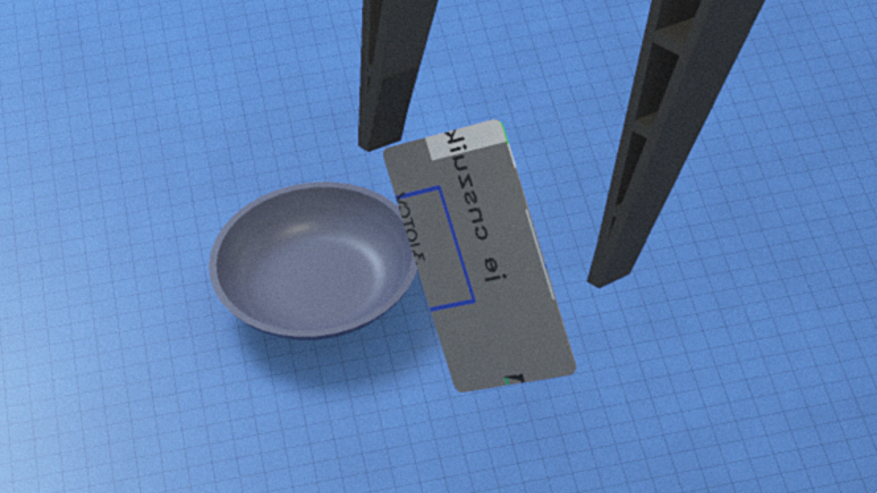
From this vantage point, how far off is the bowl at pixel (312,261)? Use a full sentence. In camera coordinates, the bowl at pixel (312,261) has a depth of 98.6 cm.
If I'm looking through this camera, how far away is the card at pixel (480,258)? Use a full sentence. The card at pixel (480,258) sits 79.4 cm from the camera.
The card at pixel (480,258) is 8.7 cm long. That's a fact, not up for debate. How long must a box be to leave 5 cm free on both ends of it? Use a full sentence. That would be 18.7 cm.
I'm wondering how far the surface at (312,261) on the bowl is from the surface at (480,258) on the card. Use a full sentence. The straight-line distance between the surface at (480,258) on the card and the surface at (312,261) on the bowl is 20.8 cm.
